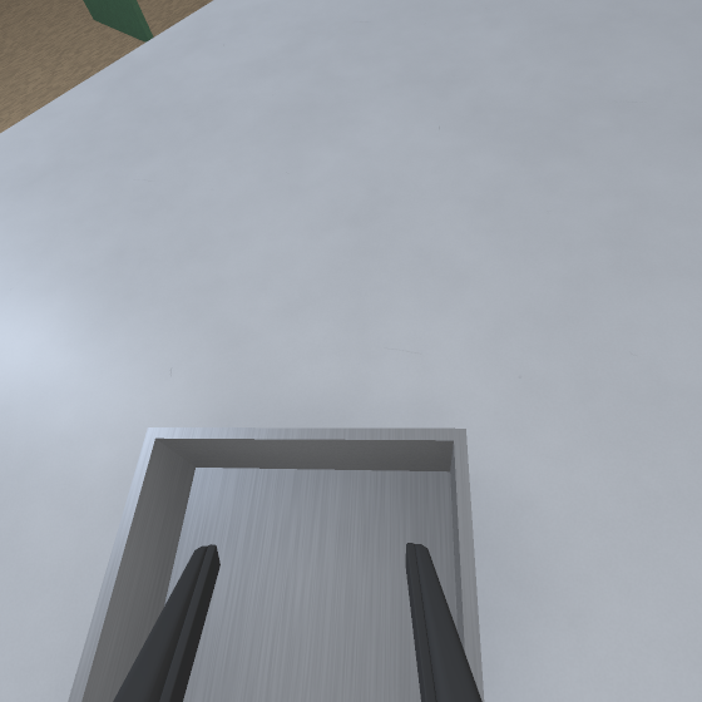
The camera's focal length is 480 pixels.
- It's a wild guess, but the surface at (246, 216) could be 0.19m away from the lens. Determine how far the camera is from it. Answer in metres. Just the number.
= 0.261
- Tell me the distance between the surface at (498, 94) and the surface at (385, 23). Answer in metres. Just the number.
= 0.122
